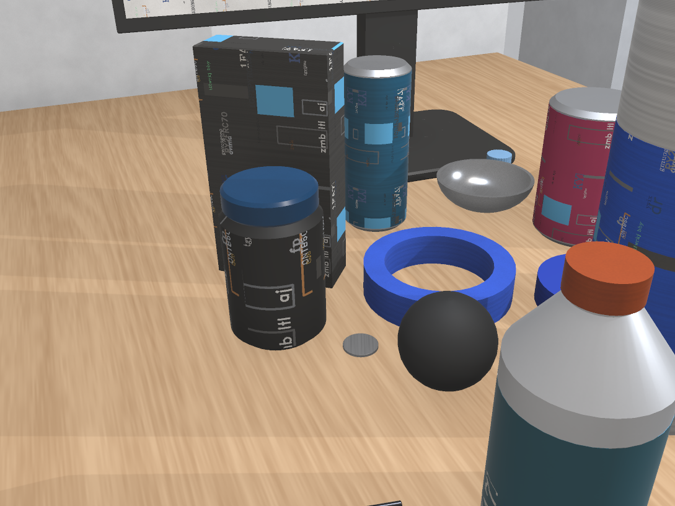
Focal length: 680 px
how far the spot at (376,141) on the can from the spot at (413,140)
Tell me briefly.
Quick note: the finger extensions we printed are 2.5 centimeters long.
21 centimeters or so.
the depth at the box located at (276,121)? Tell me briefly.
Maybe 44 centimeters.
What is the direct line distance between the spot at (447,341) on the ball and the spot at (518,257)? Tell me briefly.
Roughly 19 centimeters in a straight line.
